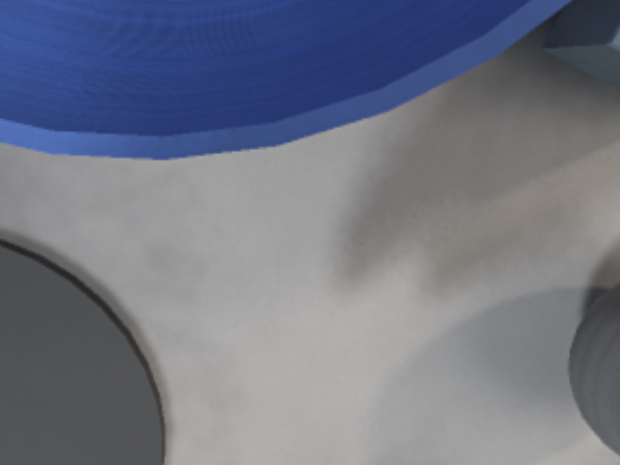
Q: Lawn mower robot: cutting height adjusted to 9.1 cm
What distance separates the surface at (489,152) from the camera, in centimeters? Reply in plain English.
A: It's 14.6 cm away.
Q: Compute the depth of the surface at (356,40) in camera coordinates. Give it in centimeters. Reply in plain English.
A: 10.5 cm or so.
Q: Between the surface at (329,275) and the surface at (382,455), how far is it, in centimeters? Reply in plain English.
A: About 4.4 cm, straight-line.
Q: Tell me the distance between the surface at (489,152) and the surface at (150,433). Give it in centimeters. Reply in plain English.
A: That's roughly 9.3 cm.
